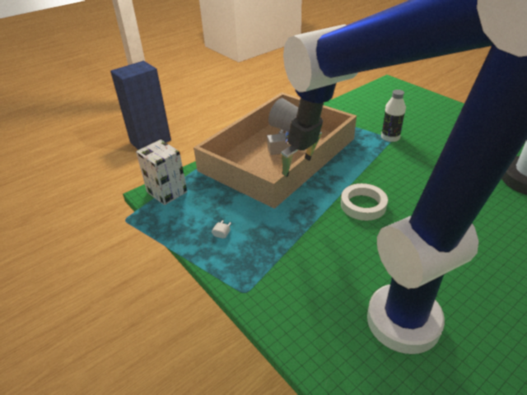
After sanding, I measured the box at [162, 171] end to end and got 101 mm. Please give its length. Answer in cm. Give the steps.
Real span ≈ 10.1 cm (from the question)
So the length is 10.1 cm.
